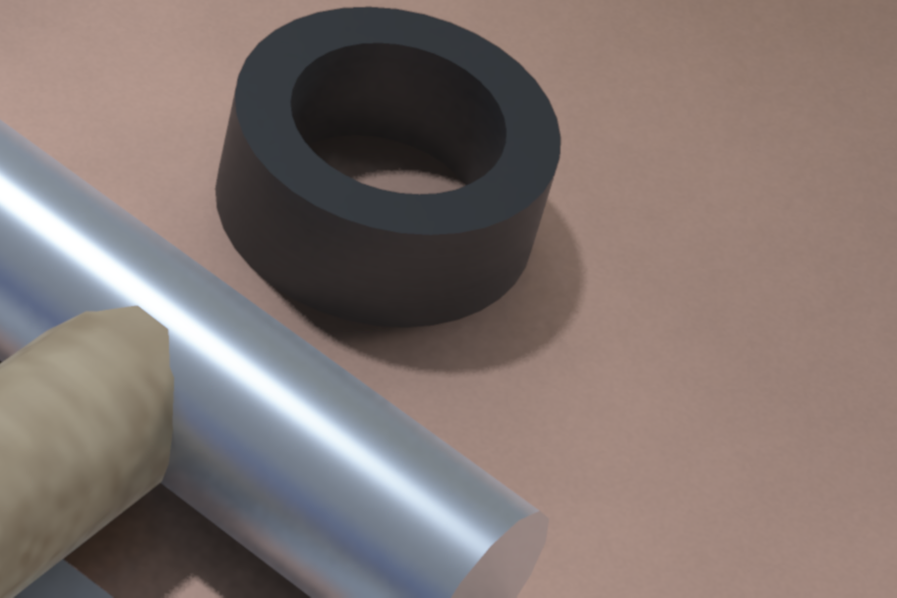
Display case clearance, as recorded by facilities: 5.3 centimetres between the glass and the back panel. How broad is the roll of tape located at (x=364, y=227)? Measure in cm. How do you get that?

Depth ~ 46.7 cm
Opposite edges: (230, 119), (542, 215)
Size in pixels = sqrt((542 - 230)**2 + (215 - 119)**2) = 326 px
Focal length ~ 3250 px
Real size = depth * size in pixels / focal length = 46.7 * 326 / 3250 = 4.7 cm
